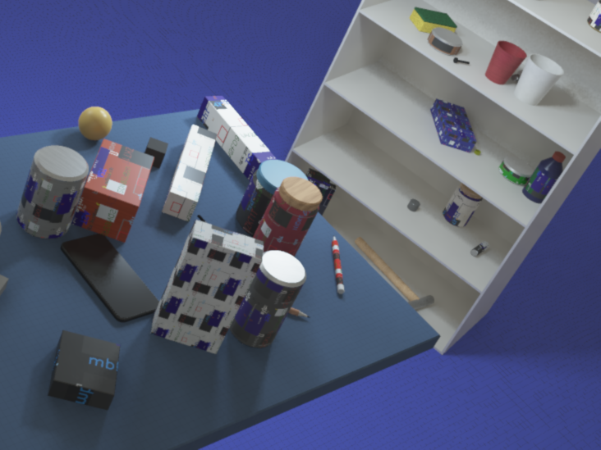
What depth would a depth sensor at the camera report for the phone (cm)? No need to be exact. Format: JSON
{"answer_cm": 135}
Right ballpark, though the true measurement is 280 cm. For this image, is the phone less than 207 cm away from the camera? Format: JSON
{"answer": false}
